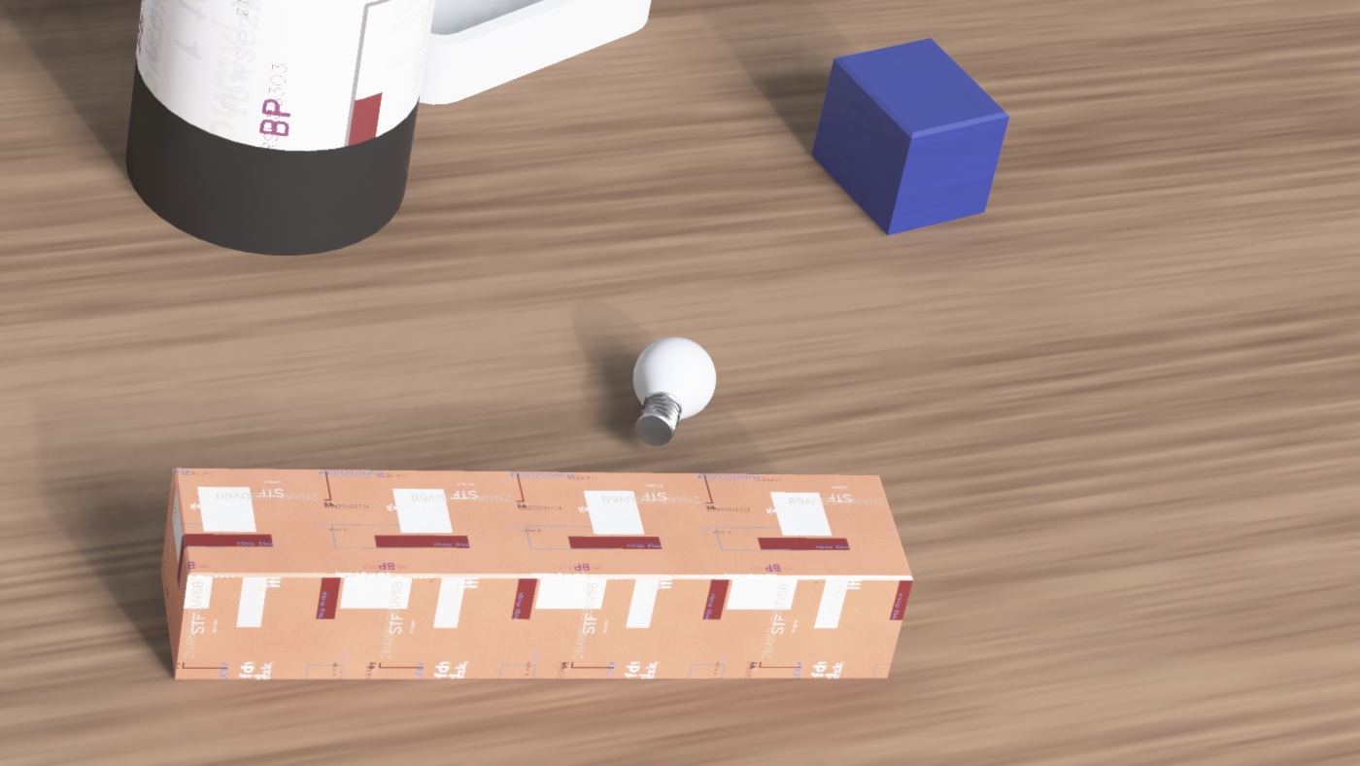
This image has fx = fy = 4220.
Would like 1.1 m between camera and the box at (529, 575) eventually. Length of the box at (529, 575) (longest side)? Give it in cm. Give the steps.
Depth ≈ 115.8 cm
Opposite edges: (161, 574), (910, 574)
Span in pixels = 910 − 161 = 749 px
True span = depth × span in pixels ÷ focal length = 115.8 × 749 ÷ 4220 = 20.6 cm
